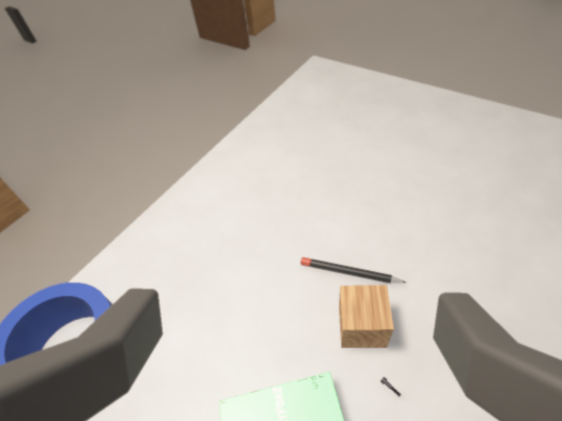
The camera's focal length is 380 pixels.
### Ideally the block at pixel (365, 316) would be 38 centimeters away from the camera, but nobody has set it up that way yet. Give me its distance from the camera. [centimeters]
33.3 cm.

